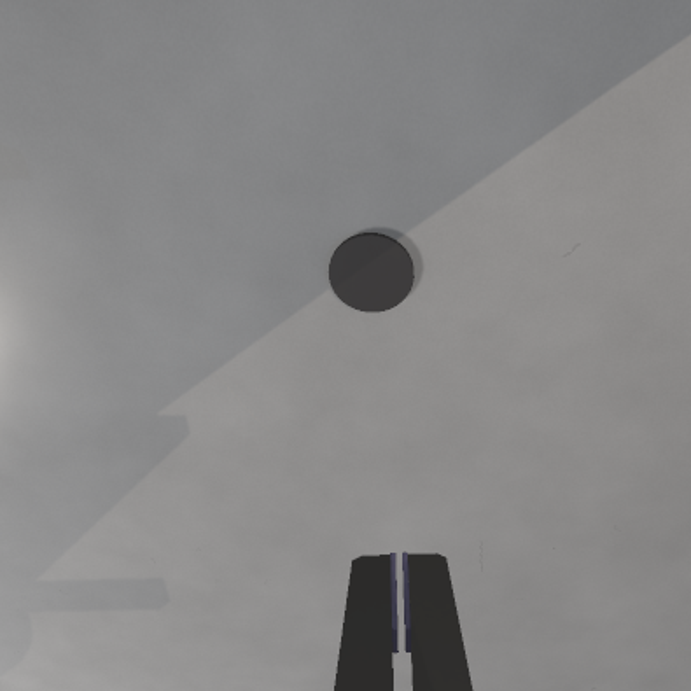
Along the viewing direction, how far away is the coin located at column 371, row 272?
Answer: 20.7 centimeters
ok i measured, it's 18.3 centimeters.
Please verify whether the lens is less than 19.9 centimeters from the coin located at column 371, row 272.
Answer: yep
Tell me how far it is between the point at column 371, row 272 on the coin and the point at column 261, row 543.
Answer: 11.3 centimeters
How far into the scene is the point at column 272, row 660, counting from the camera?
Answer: 28 centimeters
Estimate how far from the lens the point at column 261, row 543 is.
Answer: 24.3 centimeters
